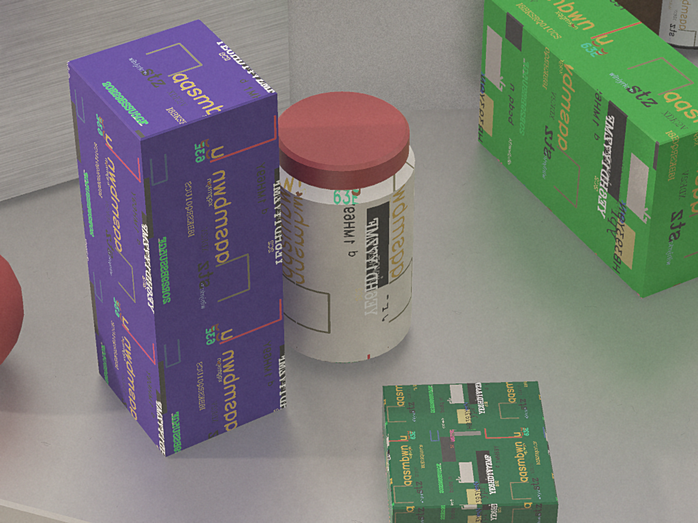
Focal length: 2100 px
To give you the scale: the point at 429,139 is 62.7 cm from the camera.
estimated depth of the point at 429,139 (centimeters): 62.7
